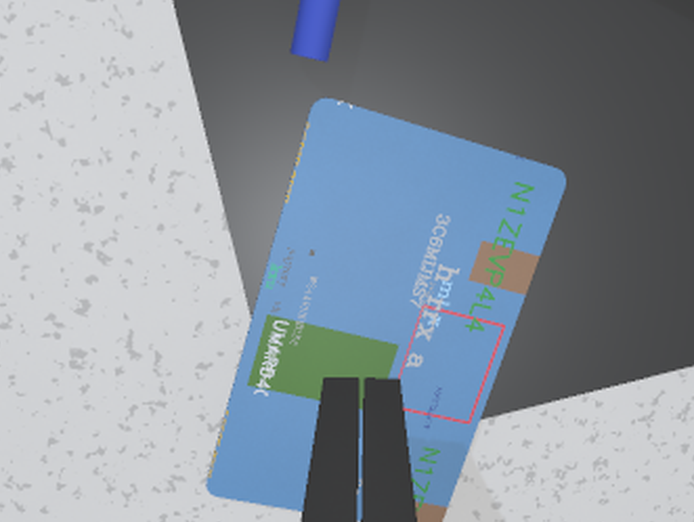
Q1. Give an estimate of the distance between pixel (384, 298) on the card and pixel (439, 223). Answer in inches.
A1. 0.7

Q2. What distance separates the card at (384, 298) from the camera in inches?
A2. 6.1

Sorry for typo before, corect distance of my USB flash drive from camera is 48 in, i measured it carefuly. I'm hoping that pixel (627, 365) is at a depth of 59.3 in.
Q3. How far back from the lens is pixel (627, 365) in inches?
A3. 6.6

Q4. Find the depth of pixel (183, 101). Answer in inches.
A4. 5.5

